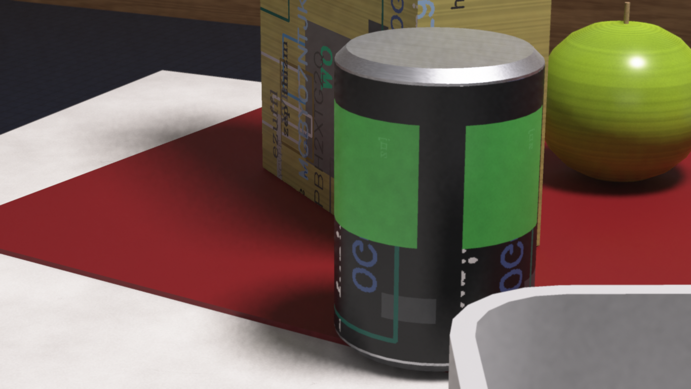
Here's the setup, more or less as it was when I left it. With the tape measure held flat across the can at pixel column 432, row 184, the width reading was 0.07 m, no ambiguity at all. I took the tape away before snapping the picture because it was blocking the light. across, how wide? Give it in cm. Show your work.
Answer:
Actual size = 7.0 cm, as given
Answer: 7.0 cm
